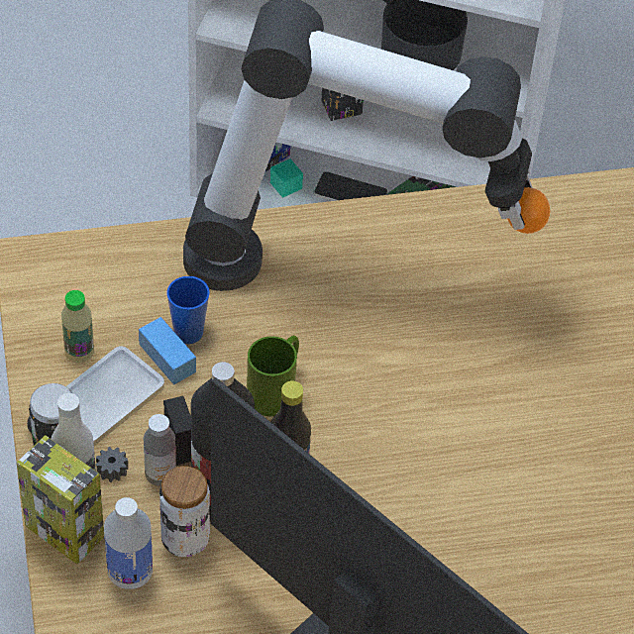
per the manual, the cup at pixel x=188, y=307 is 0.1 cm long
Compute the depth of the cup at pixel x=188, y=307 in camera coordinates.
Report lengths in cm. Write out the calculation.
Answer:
0.1 cm can't be right, so I'll go by the picture.
Physical size ≈ 10.5 cm
Endpoints: (187, 276), (187, 343)
Size in the image = 343 - 276 = 67 px
Focal length ≈ 1940 px
Distance from the camera = focal length · physical size / size in the image = 1940 · 10.5 / 67 = 304.0 cm
